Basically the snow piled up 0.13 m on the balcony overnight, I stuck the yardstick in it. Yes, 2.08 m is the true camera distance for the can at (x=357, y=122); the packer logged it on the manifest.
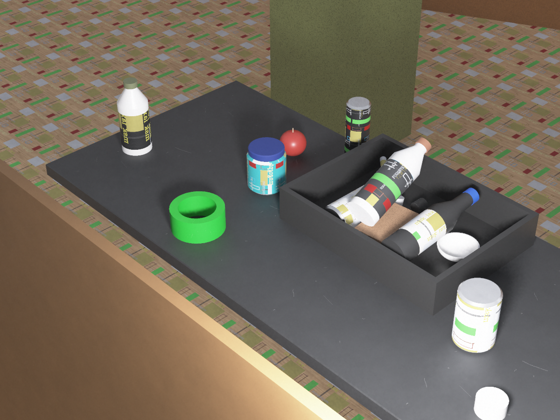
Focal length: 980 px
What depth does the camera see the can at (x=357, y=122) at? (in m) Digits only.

2.08

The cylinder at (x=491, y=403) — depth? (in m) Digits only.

1.53

